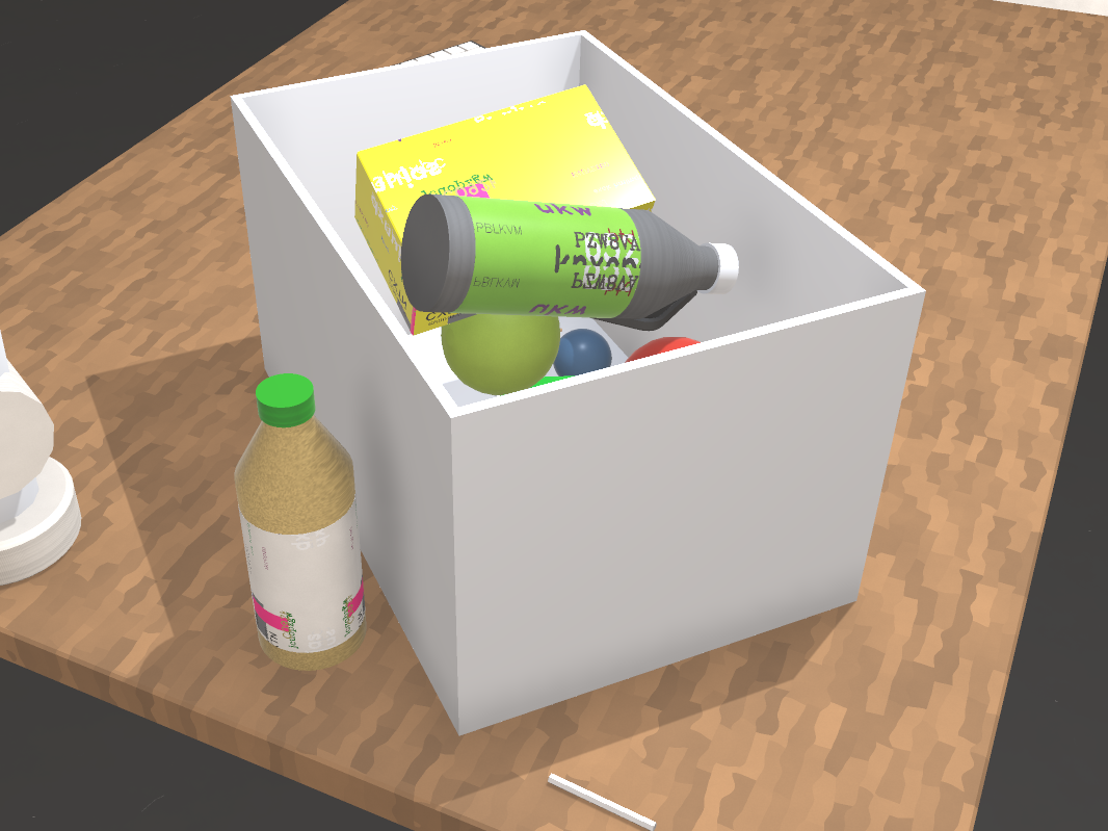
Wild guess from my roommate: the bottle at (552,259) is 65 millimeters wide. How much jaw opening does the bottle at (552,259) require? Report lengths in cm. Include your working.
Distance ≈ 74.9 cm
Edges: (567, 316), (572, 204)
Size in pixels = √((572 − 567)² + (316 − 204)²) = 112 px
Focal length ≈ 1370 px
Real size = distance × size in pixels / focal length = 74.9 × 112 / 1370 = 6.1 cm
